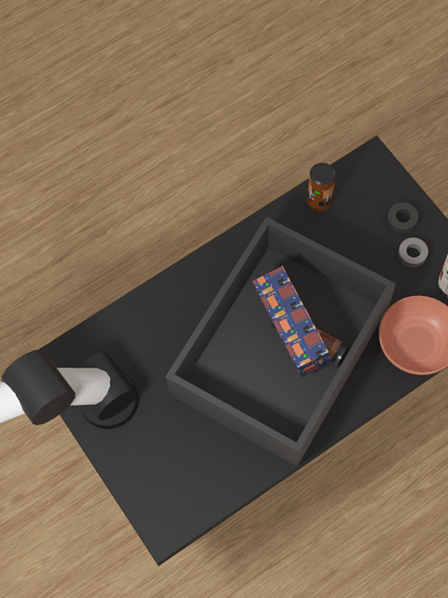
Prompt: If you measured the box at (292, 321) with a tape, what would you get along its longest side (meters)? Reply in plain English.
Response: Probably 0.22 meters.

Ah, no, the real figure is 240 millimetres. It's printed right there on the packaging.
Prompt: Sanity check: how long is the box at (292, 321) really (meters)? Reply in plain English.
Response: The answer is 0.24 meters.

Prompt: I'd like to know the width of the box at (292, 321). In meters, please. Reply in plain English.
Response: 0.08 meters wide.

